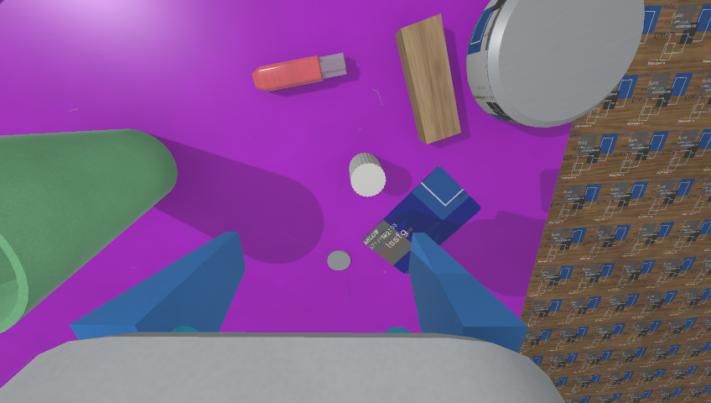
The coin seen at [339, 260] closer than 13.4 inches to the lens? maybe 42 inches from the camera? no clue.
yes
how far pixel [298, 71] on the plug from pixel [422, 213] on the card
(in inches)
5.3
